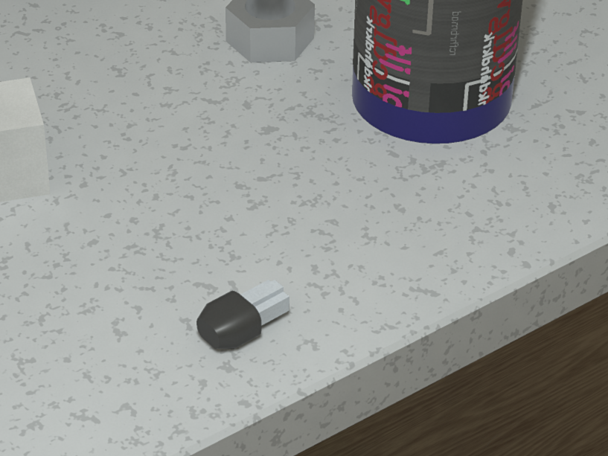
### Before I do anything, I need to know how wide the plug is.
1.8 cm

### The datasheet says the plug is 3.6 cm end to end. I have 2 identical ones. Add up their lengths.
7.2 cm

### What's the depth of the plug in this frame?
72.7 cm

